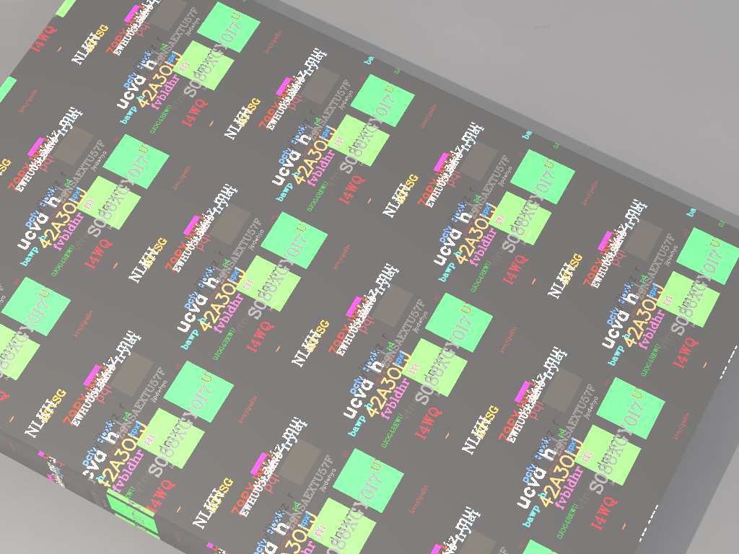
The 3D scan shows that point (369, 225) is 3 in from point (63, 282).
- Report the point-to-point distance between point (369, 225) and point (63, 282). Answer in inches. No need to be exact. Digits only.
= 3
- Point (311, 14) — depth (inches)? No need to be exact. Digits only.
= 19
